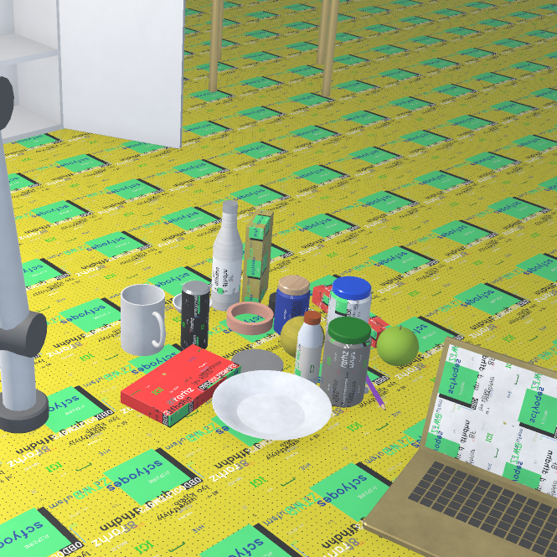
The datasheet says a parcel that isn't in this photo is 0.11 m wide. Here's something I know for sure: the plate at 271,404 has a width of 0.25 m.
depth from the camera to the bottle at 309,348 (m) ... 2.13
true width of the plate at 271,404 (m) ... 0.25
